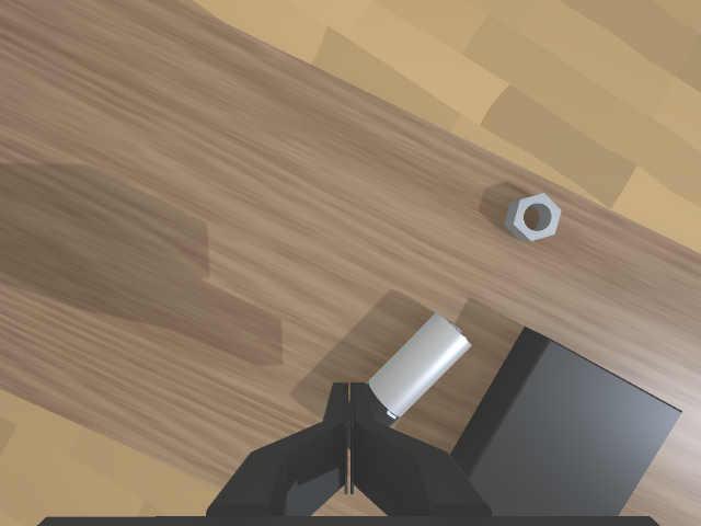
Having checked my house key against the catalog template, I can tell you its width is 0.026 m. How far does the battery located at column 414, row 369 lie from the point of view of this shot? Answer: Roughly 0.153 m.
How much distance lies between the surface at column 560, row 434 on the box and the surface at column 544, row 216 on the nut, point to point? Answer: They're about 0.096 m apart.
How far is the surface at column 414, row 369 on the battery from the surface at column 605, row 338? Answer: Looks like 0.099 m.
